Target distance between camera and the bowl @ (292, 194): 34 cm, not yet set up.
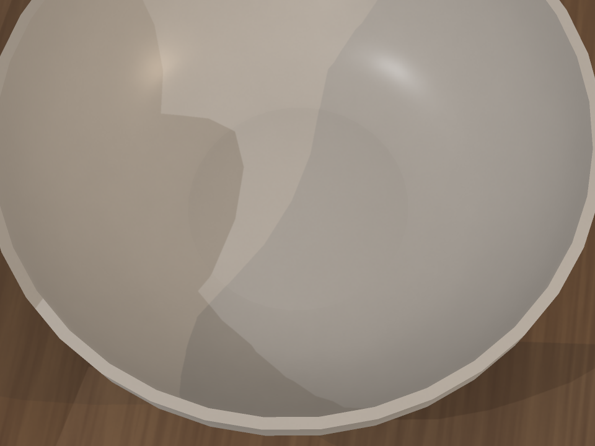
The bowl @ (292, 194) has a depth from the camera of 44.2 cm.
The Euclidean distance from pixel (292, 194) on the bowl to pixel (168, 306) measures 4.8 cm.
